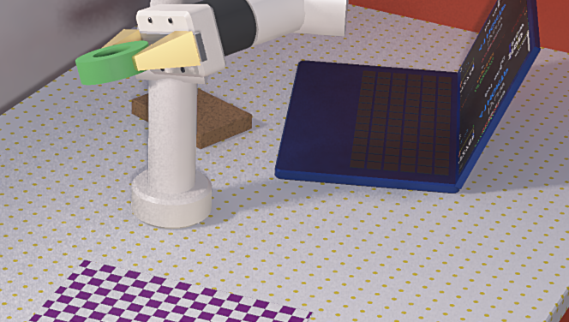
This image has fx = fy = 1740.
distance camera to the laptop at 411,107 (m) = 2.1
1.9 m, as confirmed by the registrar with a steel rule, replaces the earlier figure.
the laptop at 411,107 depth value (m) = 1.9
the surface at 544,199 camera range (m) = 1.75
